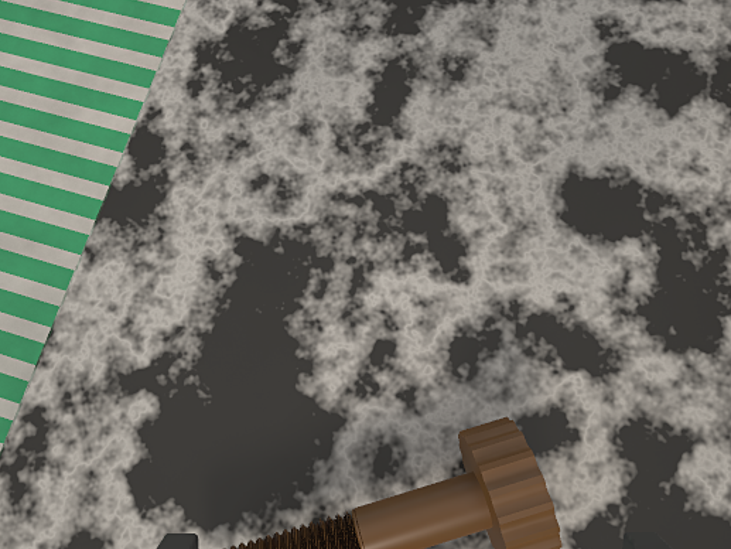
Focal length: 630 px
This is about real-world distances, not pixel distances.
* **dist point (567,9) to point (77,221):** 84.8 centimetres.
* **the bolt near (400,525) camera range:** 16.6 centimetres.
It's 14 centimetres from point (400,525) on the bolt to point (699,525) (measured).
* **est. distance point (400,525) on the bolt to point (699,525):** 14 centimetres.
